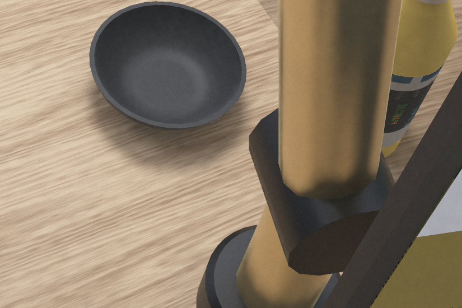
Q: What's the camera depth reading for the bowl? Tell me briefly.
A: 736 millimetres from the camera.
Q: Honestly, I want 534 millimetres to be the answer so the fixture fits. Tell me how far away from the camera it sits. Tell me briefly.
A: Looks like 736 millimetres.
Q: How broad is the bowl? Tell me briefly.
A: About 96 millimetres across.
